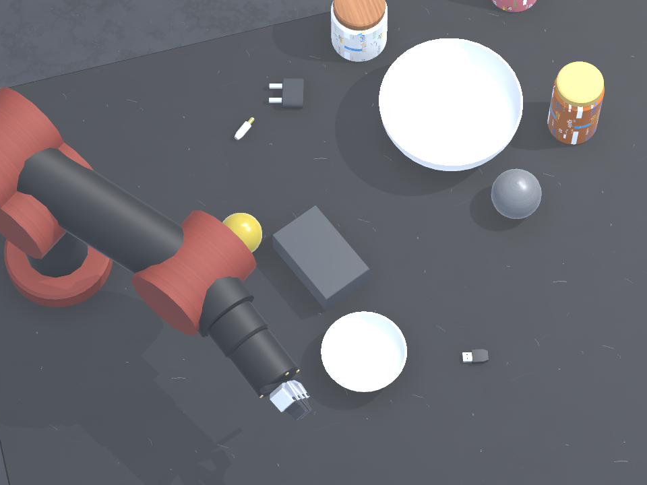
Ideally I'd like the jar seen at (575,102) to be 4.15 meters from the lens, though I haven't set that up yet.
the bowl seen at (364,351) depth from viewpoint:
2.84 meters.
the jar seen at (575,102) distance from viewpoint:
2.86 meters.
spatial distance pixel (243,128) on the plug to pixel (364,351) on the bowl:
0.36 meters.
